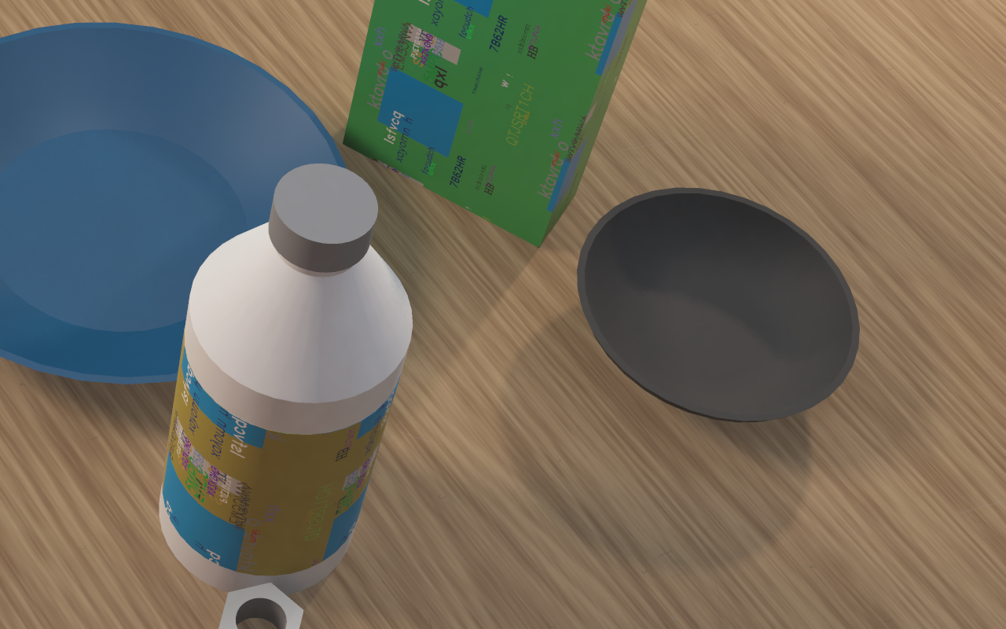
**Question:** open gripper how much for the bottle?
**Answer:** 6.7 centimetres

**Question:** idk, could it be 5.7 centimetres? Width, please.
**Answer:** 6.7 centimetres

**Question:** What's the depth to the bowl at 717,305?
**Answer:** 79.1 centimetres

